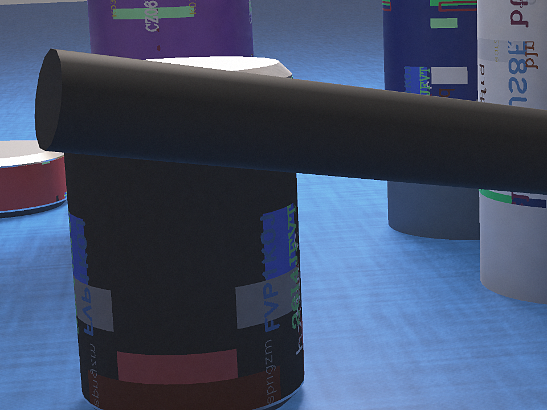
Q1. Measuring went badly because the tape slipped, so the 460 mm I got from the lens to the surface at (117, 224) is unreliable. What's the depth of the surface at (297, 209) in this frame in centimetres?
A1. 40.7

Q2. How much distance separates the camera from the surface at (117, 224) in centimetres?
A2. 37.8

